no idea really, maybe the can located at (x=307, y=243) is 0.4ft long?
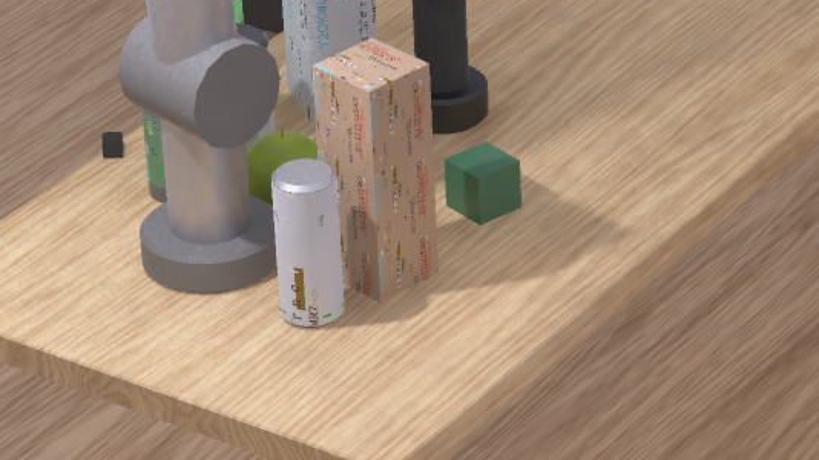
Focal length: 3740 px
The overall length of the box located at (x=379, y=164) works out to 0.7ft.
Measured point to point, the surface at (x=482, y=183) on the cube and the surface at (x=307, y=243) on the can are 0.7ft apart.
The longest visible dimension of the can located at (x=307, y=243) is 0.5ft.
